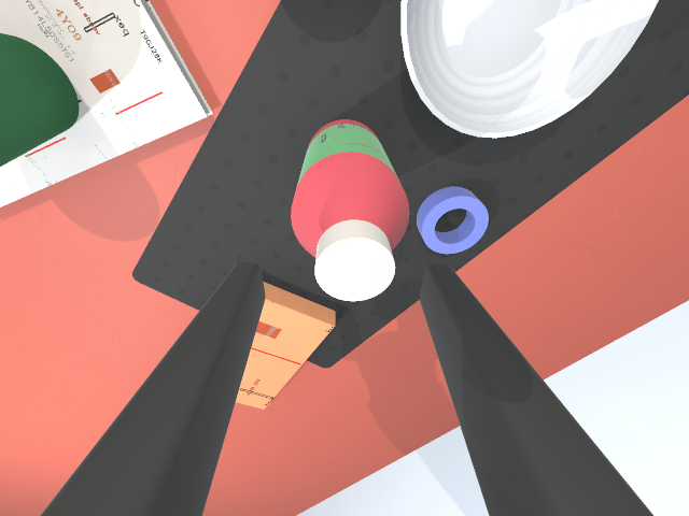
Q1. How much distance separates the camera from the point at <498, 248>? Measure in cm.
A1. The camera is 27.2 cm from the point at <498, 248>.

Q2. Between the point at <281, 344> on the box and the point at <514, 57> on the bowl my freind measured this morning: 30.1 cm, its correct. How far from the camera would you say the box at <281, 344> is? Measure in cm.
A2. The camera is 30.5 cm from the box at <281, 344>.

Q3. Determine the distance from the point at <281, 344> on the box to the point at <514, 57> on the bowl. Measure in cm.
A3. It's 30.1 cm, as stated.

